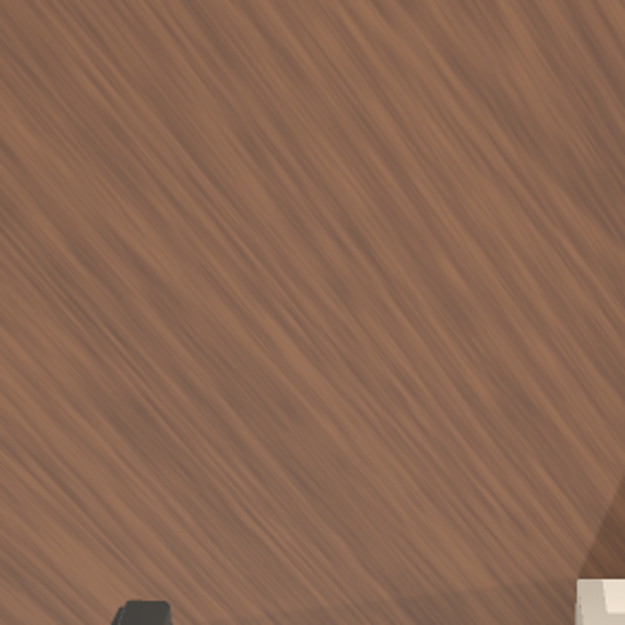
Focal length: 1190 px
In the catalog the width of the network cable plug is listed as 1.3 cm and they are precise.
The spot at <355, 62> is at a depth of 21.7 cm.
